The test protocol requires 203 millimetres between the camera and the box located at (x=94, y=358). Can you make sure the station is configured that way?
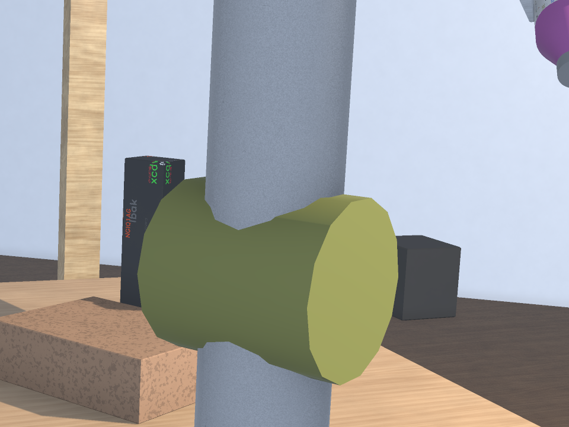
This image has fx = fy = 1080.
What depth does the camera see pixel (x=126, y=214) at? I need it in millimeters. 1010
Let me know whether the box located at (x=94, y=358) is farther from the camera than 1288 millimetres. nope
